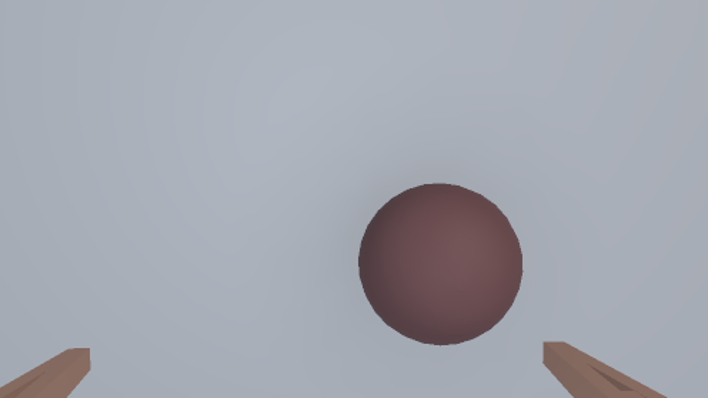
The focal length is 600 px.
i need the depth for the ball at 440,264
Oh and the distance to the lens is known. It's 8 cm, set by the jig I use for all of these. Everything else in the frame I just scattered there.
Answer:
8 cm
